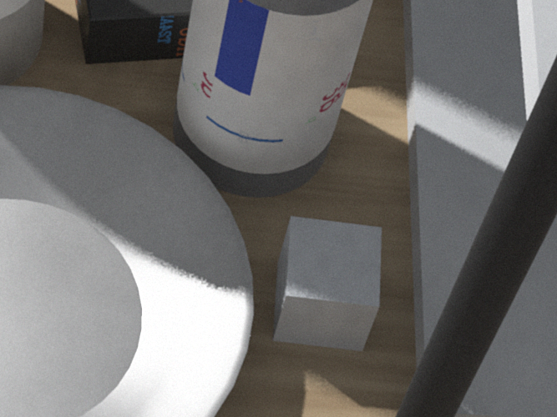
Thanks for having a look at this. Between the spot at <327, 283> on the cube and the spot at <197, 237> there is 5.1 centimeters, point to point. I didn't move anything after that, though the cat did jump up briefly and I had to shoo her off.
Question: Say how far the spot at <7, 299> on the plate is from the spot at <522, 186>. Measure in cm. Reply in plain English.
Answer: Straight line: 21.1 centimeters.

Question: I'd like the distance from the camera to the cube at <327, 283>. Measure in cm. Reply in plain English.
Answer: 61.5 centimeters from the camera.

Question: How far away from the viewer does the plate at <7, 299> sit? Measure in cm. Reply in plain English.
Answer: The depth is 62.5 centimeters.

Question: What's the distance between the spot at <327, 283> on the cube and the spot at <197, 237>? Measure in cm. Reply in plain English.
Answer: It comes to 5.1 centimeters.

